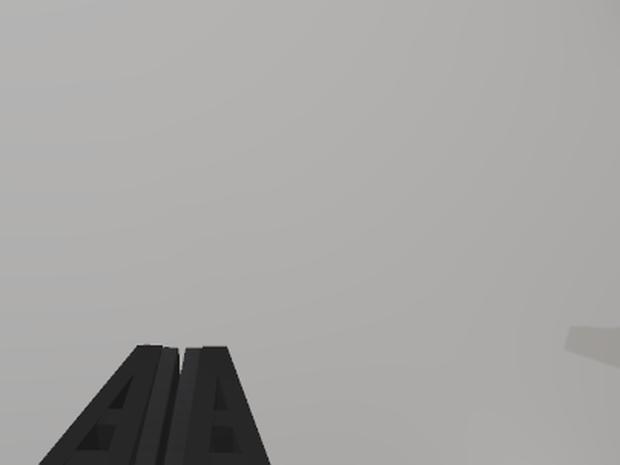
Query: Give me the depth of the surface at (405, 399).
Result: 14 centimetres.
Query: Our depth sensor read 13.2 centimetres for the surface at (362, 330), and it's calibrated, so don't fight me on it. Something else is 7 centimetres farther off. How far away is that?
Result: 20.2 centimetres.
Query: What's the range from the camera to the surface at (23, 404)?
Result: 13.3 centimetres.
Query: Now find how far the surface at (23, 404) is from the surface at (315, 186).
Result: 7.9 centimetres.
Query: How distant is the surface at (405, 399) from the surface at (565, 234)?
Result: 4.7 centimetres.
